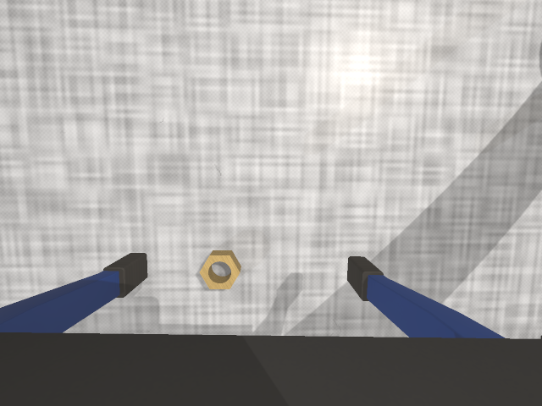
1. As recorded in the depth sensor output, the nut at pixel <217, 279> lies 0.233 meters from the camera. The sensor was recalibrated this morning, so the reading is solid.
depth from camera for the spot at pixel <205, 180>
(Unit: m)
0.232 m
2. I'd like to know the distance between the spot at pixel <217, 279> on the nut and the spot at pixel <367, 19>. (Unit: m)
0.258 m
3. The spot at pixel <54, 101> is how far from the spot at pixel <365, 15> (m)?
0.27 m
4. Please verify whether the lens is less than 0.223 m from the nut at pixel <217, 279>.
no
